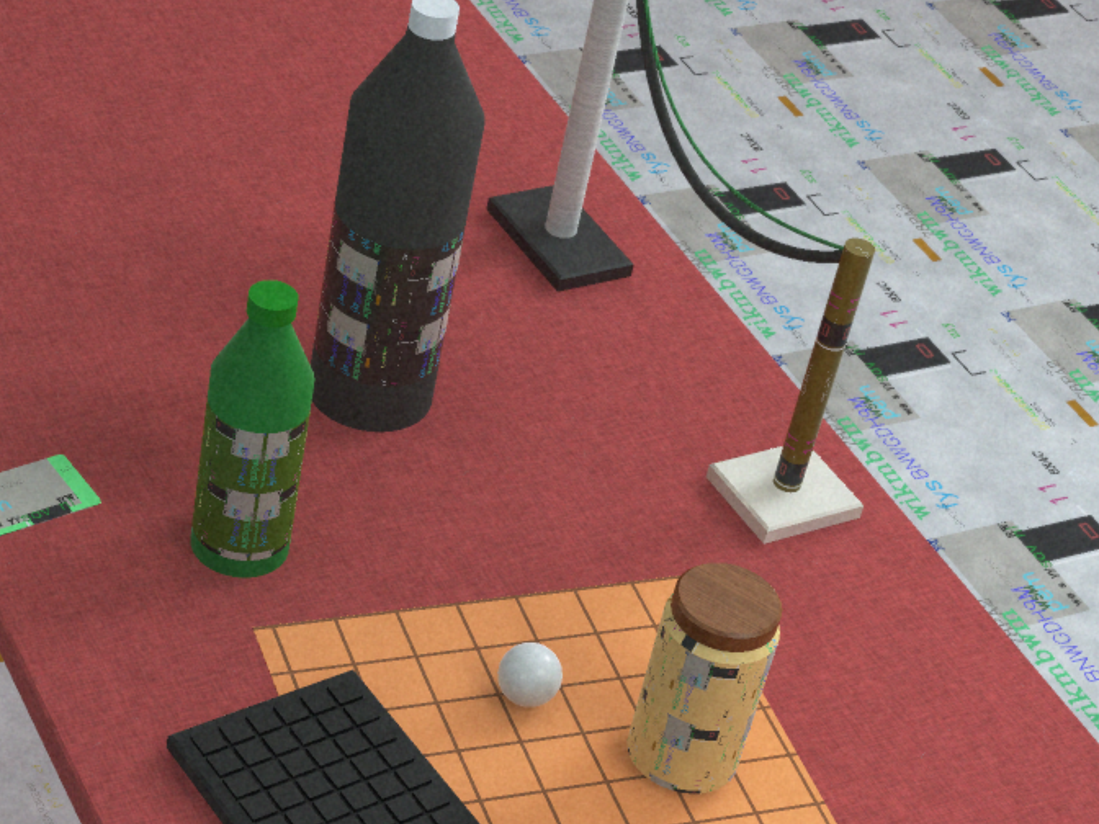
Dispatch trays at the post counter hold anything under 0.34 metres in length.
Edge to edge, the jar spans 0.07 metres.
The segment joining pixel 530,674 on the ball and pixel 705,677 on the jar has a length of 0.13 metres.
